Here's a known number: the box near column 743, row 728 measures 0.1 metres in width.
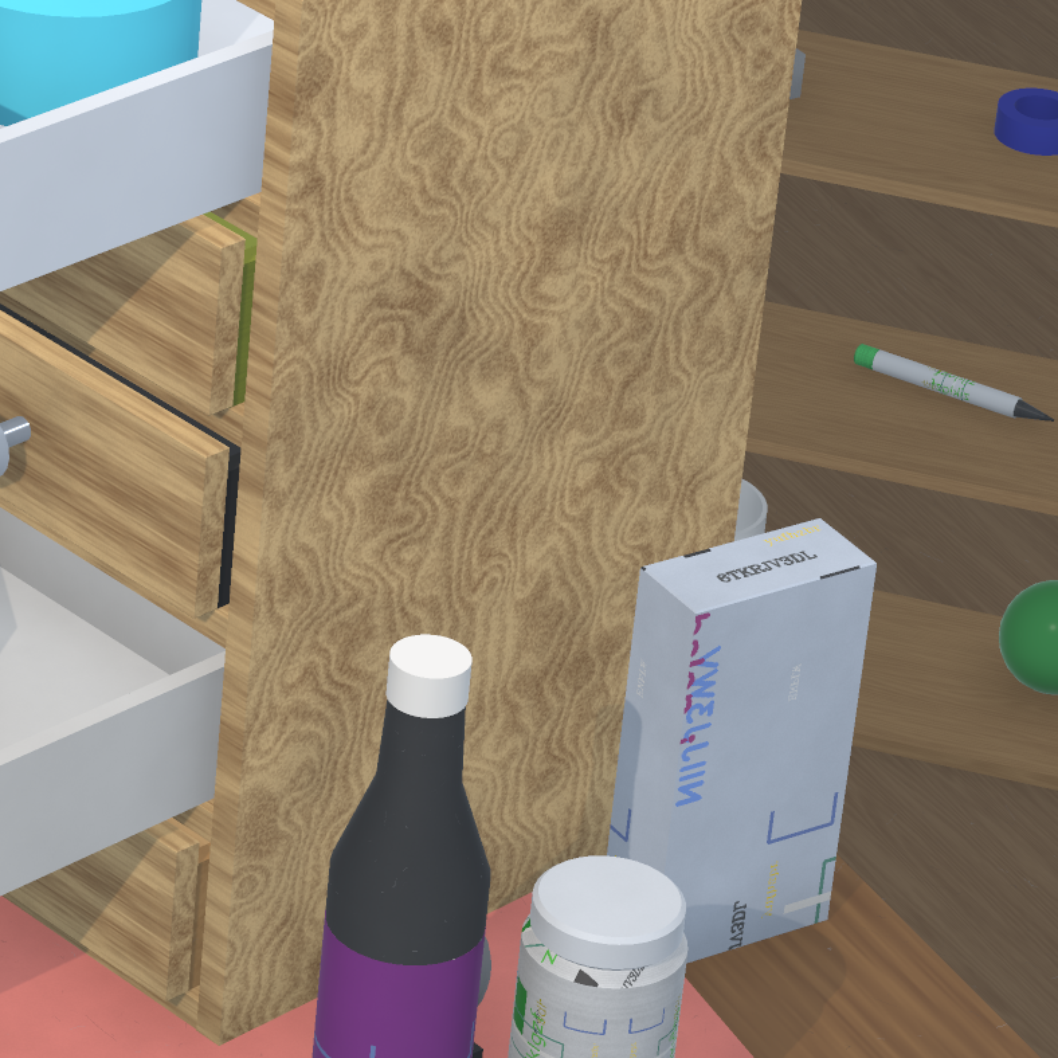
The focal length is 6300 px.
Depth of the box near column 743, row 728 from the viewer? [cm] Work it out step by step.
Real size ≈ 10.0 cm (given)
Edge pixels: (622, 724), (850, 753)
Size in the image = √((850 - 622)² + (753 - 724)²) = 230 px
Distance from the camera = focal length · real size / size in the image = 6300 · 10.0 / 230 = 273.9 cm
